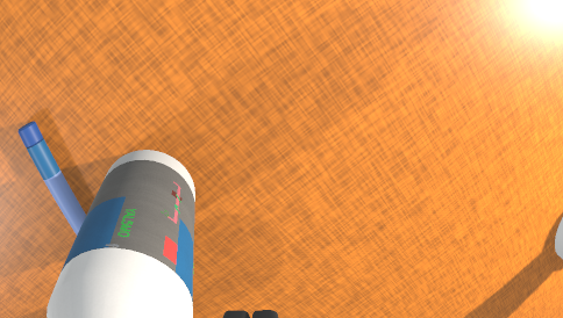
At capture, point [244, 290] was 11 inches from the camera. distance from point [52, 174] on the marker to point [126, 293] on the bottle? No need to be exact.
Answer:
The Euclidean distance from point [52, 174] on the marker to point [126, 293] on the bottle measures 5 inches.
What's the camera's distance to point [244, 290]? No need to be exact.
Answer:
Seen from the camera, point [244, 290] lies at a depth of 11 inches.
